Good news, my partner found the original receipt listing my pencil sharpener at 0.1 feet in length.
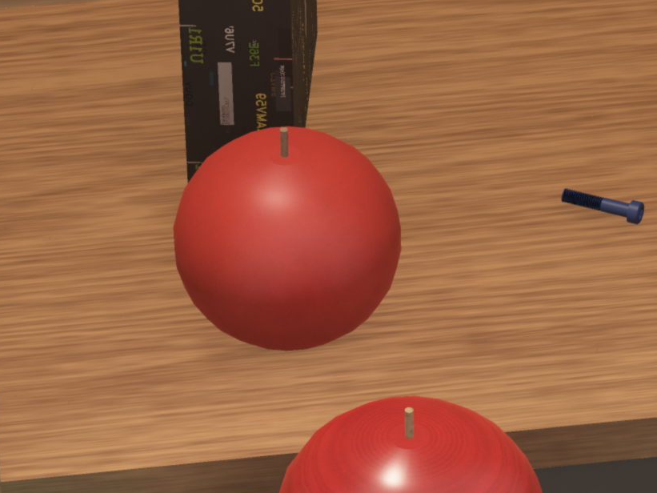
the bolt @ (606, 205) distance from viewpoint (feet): 4.6
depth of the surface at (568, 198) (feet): 4.6
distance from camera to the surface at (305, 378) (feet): 4.4
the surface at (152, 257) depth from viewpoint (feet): 4.5
